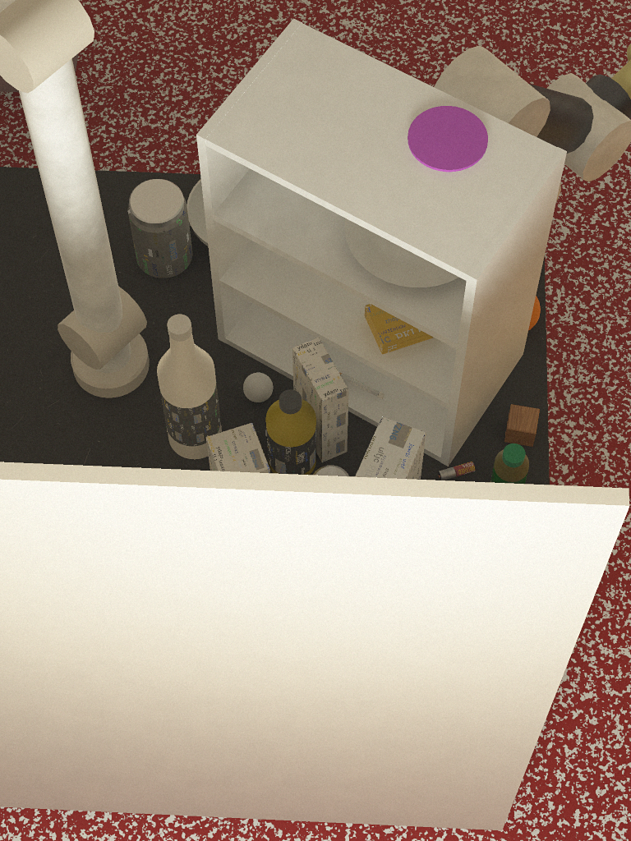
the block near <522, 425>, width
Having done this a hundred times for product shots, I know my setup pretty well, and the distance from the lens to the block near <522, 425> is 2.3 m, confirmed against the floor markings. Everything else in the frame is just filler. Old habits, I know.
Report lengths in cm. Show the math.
Depth = 230.0 cm (as stated)
Endpoints: (507, 422), (536, 427)
Apparent span = sqrt((536 - 507)^2 + (427 - 422)^2) = 29 px
Focal length ≈ 1630 px
Actual span = depth * apparent span / focal length = 230.0 * 29 / 1630 = 4.1 cm
